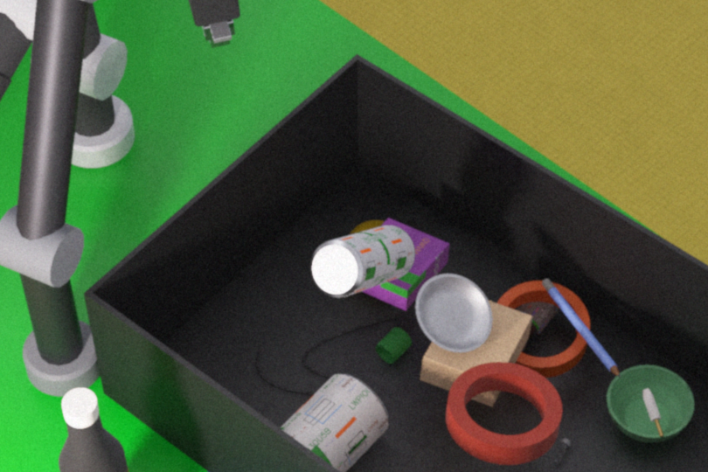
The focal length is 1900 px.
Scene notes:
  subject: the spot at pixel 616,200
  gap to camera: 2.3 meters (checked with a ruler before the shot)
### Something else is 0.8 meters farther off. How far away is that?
3.1 meters

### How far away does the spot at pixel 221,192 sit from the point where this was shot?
approximately 1.39 meters

